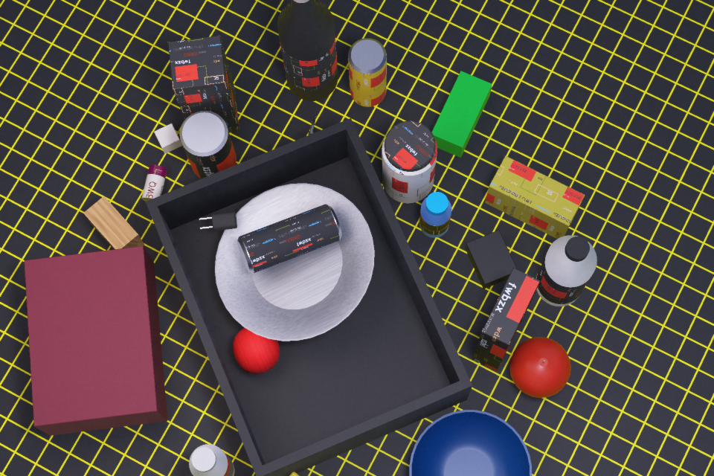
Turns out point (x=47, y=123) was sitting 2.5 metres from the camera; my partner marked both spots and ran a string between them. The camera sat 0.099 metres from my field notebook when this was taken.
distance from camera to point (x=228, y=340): 2.38 metres
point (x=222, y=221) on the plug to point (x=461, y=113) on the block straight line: 0.46 metres
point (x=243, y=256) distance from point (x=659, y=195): 0.74 metres
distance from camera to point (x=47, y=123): 2.5 metres
